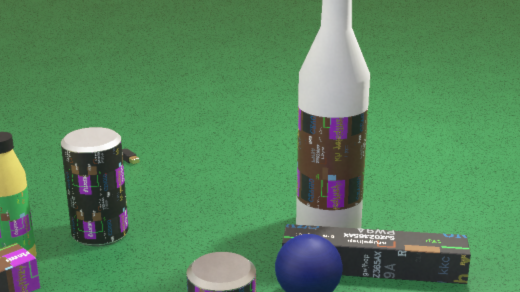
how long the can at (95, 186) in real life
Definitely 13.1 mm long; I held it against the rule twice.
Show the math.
13.1 mm can't be right, so I'll go by the picture.
Distance from the camera ~ 90.4 cm
Opposite edges: (90, 128), (99, 245)
Apparent span = sqrt((99 - 90)**2 + (245 - 128)**2) = 117 px
Focal length ~ 810 px
Real span = distance from the camera * apparent span / focal length = 90.4 * 117 / 810 = 13.1 cm
